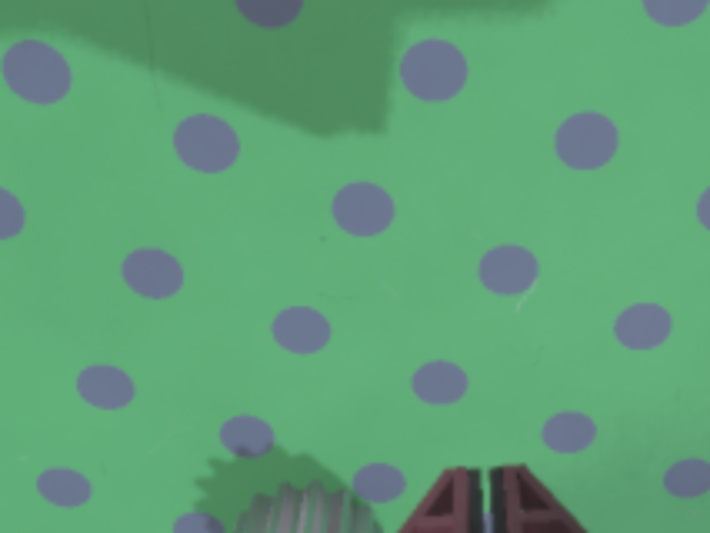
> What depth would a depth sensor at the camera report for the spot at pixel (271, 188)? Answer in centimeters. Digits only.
20
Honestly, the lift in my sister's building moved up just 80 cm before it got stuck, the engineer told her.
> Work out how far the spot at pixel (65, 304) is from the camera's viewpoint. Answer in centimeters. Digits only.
21
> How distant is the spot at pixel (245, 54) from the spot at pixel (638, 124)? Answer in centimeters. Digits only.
7
